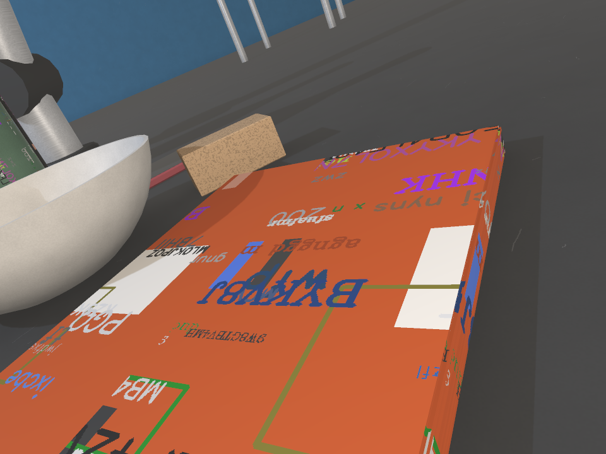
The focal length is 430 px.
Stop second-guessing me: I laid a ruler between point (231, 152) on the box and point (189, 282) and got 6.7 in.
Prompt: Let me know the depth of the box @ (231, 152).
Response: Approximately 13.1 in

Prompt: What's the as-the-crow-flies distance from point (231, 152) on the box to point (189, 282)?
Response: 6.7 in

